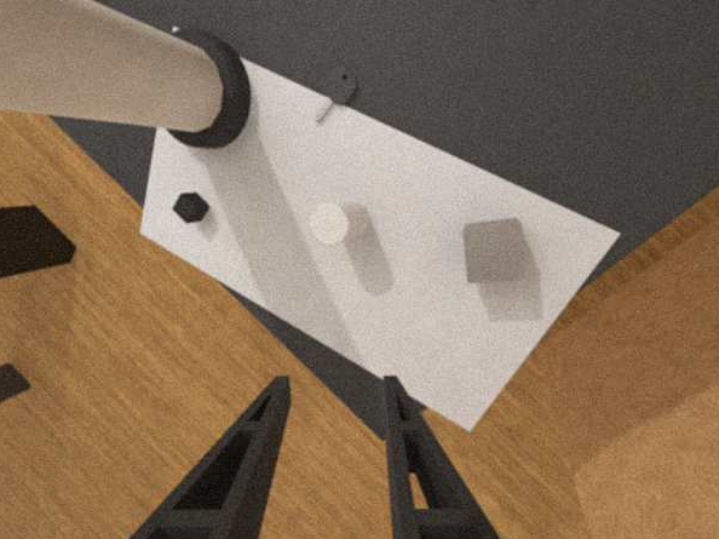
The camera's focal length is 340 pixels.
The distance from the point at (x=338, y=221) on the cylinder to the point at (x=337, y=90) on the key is 104 mm.
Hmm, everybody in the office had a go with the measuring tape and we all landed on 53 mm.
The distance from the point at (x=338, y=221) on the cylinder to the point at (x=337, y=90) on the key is 53 mm.
